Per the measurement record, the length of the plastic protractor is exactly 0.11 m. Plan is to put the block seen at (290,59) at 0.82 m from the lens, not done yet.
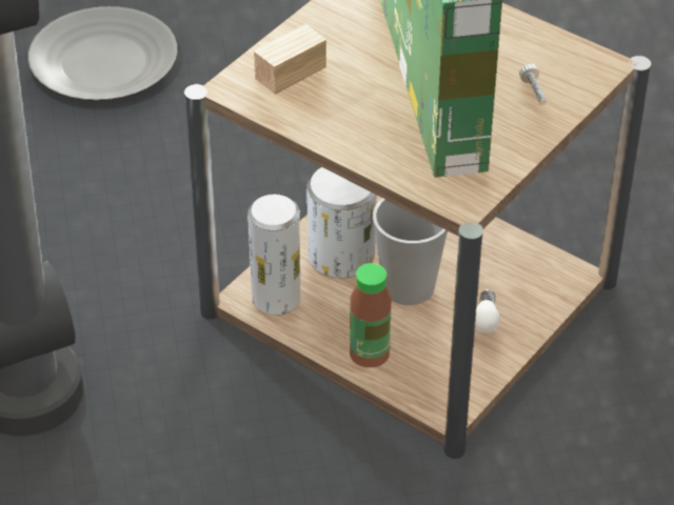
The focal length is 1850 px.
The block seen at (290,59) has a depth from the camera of 1.76 m.
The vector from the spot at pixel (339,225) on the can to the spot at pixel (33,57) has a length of 0.54 m.
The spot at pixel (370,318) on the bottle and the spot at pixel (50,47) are 0.67 m apart.
